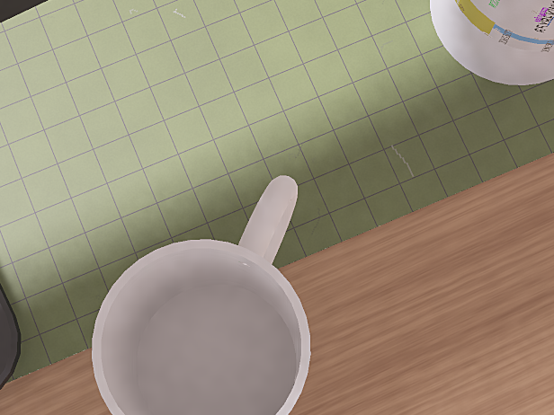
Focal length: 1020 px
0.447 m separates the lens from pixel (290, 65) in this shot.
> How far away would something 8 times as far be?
3.576 m.
